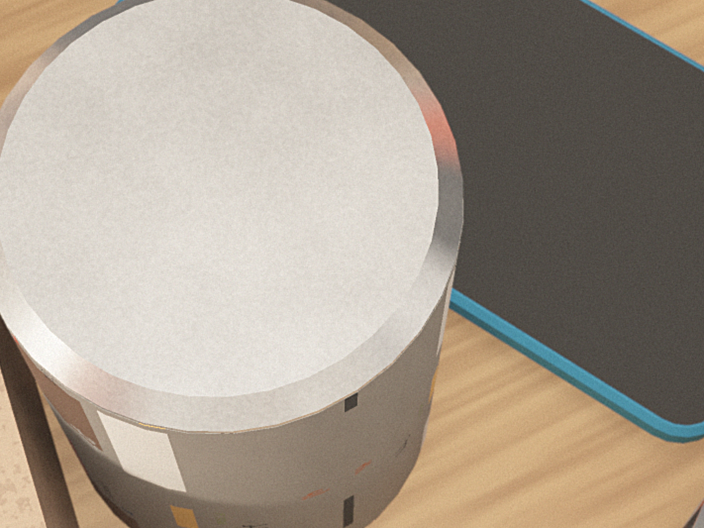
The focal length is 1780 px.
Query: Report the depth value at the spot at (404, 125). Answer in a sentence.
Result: The camera is separated from the spot at (404, 125) by 0.27 m.
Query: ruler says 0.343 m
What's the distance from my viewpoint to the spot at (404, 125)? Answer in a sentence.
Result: Measured from the camera, the spot at (404, 125) is 0.343 m away.
